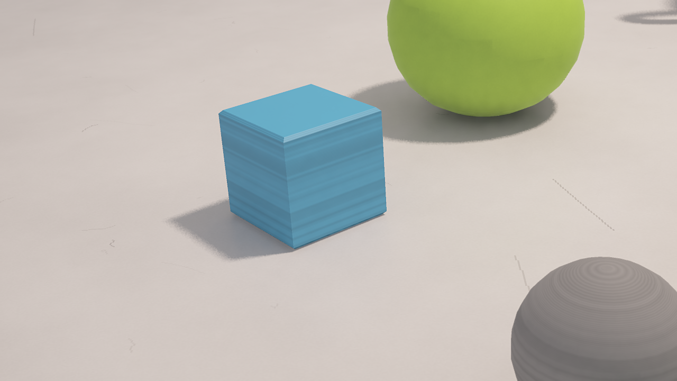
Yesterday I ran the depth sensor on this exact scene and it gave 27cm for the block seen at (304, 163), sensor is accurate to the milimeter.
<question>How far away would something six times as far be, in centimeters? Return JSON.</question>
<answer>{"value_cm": 162}</answer>
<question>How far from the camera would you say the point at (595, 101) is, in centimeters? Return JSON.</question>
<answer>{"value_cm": 37.1}</answer>
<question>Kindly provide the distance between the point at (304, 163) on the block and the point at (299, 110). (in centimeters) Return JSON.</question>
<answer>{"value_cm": 2}</answer>
